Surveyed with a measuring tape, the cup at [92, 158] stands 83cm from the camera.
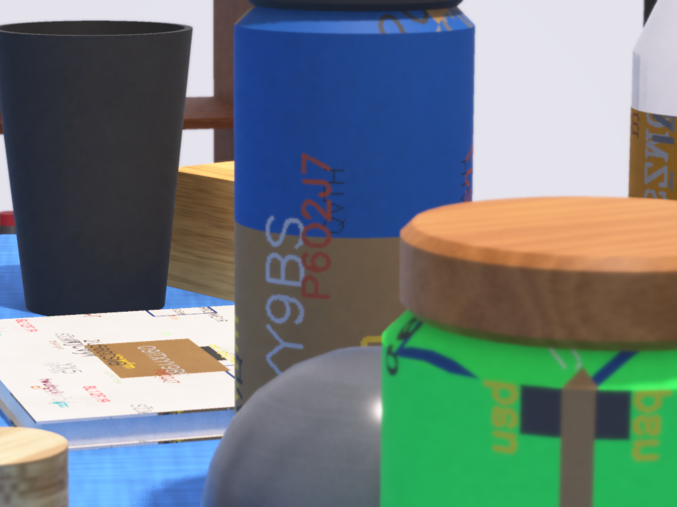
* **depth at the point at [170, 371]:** 72cm
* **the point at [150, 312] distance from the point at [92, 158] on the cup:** 6cm
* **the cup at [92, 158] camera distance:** 83cm
